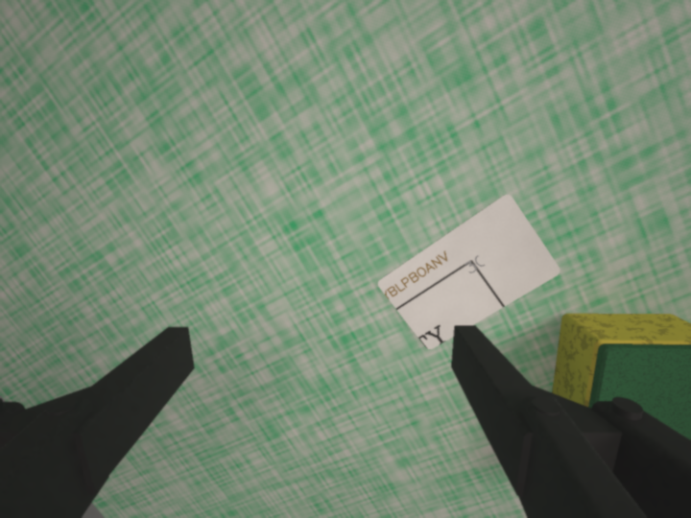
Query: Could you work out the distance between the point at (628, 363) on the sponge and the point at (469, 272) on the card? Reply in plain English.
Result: In the real scene, the point at (628, 363) on the sponge and the point at (469, 272) on the card are separated by 7.9 centimeters, point to point.
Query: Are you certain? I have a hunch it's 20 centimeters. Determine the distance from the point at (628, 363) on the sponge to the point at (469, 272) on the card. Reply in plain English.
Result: The direct distance between the point at (628, 363) on the sponge and the point at (469, 272) on the card works out to 7.9 centimeters.
